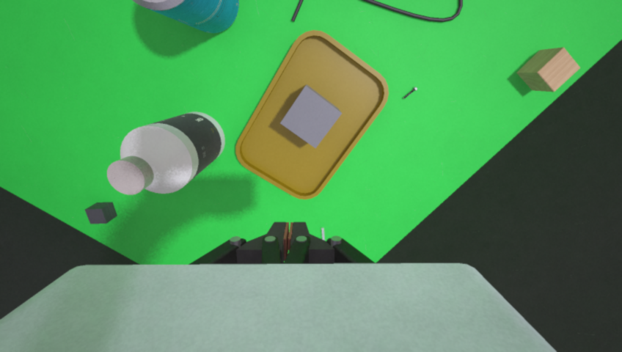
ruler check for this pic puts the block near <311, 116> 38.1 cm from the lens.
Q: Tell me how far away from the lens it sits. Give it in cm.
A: 38.1
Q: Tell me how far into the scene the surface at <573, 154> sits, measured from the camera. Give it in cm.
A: 75
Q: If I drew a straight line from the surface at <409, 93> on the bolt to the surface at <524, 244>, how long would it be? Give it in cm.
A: 59.4
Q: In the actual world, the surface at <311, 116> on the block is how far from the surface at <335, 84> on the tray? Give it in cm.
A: 8.6
